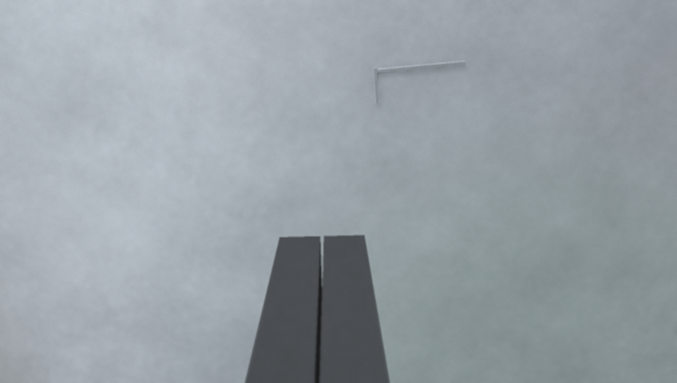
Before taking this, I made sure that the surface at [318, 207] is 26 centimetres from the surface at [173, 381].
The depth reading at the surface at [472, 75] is 38.1 centimetres.
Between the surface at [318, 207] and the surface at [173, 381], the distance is 26 centimetres.
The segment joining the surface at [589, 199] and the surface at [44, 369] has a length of 57.8 centimetres.
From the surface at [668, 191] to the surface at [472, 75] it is 21.4 centimetres.
